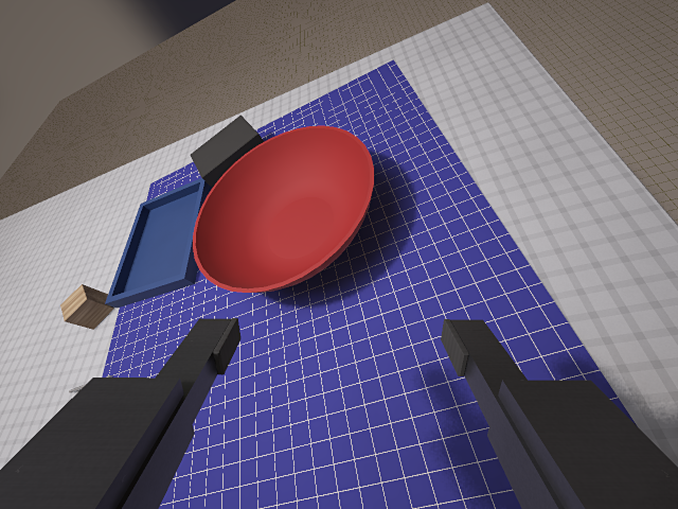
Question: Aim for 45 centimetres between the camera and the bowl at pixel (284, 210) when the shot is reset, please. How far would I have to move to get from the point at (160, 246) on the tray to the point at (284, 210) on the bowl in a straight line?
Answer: Roughly 16 centimetres in a straight line.

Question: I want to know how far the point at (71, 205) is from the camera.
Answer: Depth: 49.9 centimetres.

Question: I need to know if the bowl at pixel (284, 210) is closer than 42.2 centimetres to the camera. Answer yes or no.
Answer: Yes

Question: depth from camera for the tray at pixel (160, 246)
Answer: 34 centimetres from the camera.

